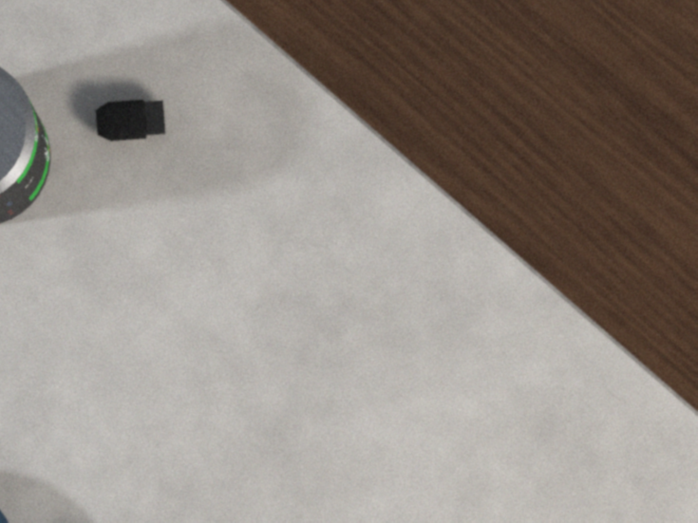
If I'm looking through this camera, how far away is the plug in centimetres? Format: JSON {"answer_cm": 153}
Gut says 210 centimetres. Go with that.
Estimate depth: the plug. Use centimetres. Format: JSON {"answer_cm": 153}
